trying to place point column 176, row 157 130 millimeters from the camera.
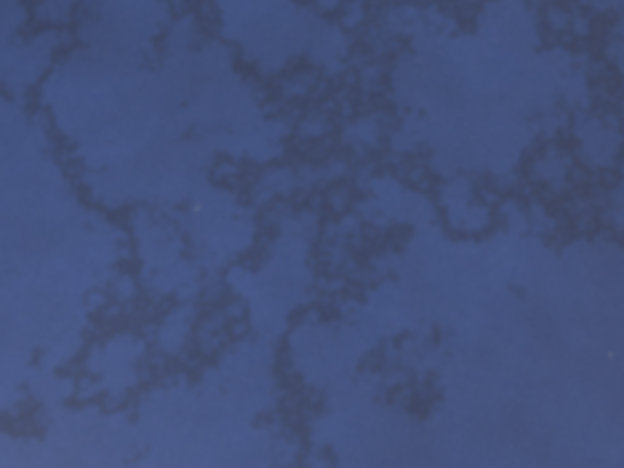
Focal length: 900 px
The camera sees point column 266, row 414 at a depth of 422 millimeters.
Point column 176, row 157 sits 454 millimeters from the camera.
